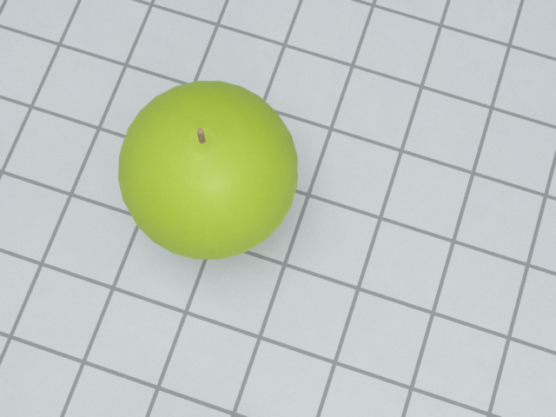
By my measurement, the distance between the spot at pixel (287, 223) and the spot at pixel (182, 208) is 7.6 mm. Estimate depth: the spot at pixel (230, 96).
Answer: 35.2 cm
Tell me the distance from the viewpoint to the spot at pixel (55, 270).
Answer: 39.7 cm
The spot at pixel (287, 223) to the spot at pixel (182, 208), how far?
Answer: Roughly 7.6 cm. The 7.6 mm figure must have the wrong number or unit.
